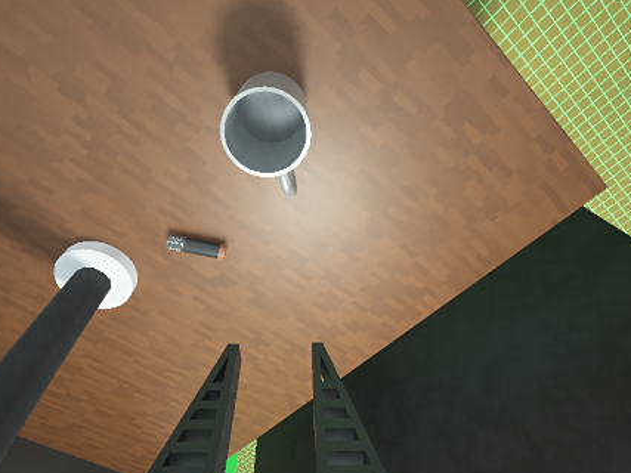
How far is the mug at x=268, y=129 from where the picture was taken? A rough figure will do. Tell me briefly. 34 cm.
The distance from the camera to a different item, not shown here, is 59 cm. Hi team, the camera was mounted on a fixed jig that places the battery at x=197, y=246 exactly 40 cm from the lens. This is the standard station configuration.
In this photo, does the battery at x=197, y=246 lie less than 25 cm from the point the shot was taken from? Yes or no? No
